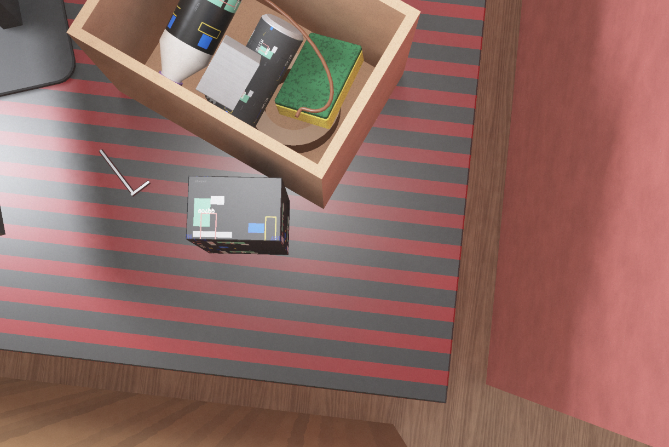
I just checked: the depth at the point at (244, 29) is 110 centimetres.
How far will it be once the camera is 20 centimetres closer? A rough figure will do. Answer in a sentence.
That would be 90 centimetres.

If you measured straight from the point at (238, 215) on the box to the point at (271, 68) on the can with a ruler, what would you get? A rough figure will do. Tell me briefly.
17 centimetres

